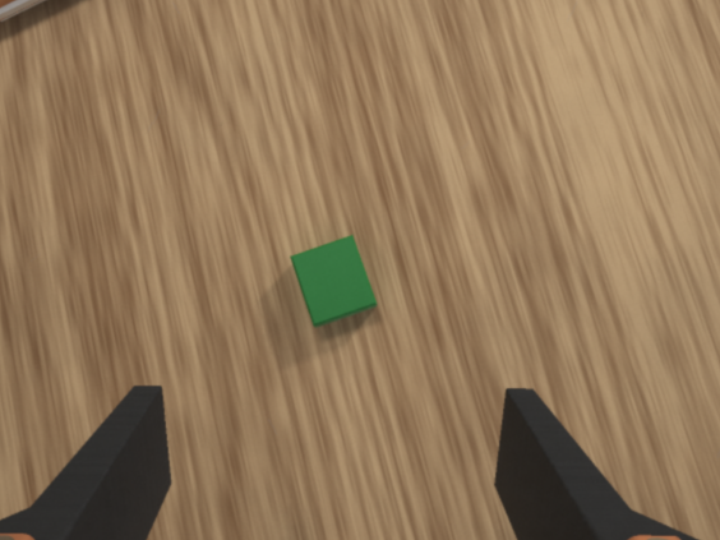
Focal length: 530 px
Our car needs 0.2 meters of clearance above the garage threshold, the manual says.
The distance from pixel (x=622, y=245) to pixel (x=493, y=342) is 0.065 meters.
